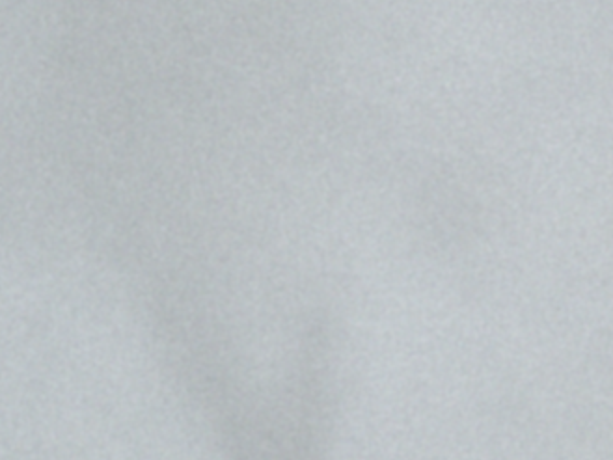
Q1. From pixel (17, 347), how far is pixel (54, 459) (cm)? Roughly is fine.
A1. 3 centimetres

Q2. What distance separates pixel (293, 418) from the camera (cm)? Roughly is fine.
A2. 17 centimetres

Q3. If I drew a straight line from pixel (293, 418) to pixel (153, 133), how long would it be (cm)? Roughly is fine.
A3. 7 centimetres

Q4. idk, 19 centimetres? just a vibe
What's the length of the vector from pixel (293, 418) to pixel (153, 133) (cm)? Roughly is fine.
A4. 7 centimetres

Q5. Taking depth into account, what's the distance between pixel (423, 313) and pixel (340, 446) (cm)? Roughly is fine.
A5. 3 centimetres

